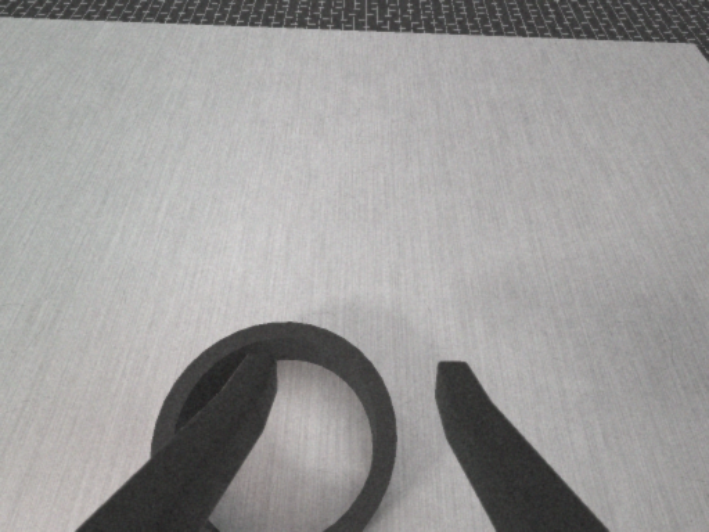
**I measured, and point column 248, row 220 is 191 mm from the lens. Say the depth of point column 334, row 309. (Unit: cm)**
16.8 centimetres from the camera.

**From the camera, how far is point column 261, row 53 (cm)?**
The camera is 26.2 centimetres from point column 261, row 53.

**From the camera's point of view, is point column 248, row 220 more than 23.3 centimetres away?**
Nope

